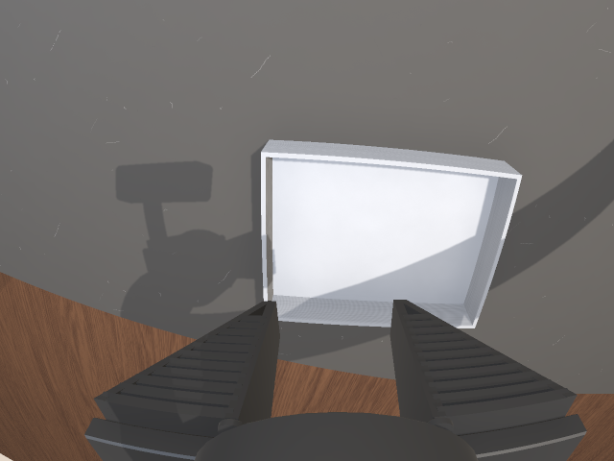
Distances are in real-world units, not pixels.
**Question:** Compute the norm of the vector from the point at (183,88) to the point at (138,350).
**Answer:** 175 cm or so.

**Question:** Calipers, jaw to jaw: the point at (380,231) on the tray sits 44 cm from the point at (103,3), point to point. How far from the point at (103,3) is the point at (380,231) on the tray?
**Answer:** Straight line: 44 cm.

